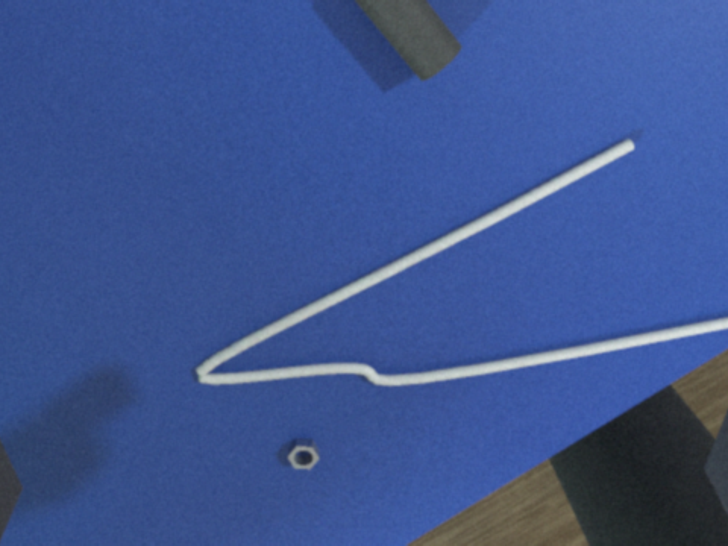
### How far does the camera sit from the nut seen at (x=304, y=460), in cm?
25.6 centimetres

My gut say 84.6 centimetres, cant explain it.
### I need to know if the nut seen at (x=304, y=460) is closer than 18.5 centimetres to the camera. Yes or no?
no

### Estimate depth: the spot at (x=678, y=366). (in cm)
25.3 centimetres

